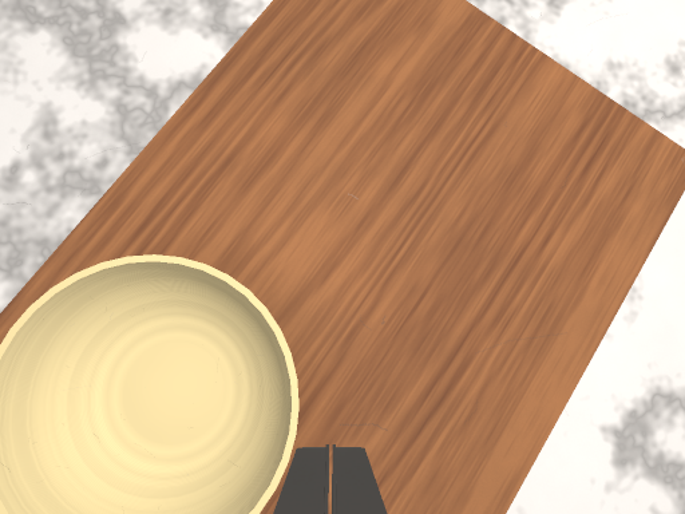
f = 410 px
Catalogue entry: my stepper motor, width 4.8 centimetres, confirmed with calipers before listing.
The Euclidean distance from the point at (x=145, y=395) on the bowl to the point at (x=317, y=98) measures 18.6 centimetres.
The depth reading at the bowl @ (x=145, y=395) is 20.1 centimetres.
